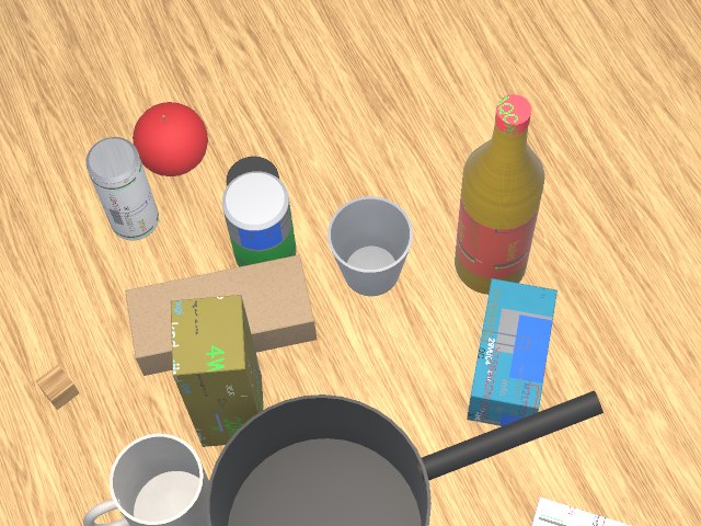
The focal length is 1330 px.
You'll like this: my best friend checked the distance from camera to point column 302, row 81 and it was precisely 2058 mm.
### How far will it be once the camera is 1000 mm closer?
1058 mm

